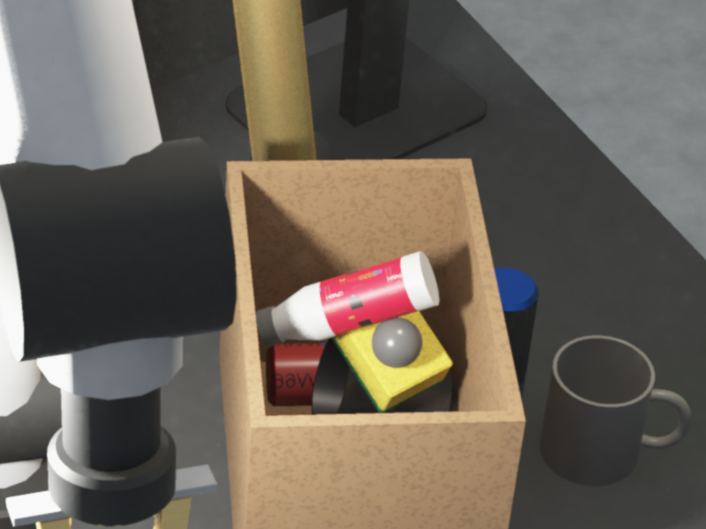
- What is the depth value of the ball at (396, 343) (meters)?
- 1.87m
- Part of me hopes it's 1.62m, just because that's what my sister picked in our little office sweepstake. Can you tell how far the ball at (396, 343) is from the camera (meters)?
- 1.87m
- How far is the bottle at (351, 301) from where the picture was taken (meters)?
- 1.86m
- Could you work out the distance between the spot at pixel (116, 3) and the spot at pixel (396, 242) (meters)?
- 0.76m
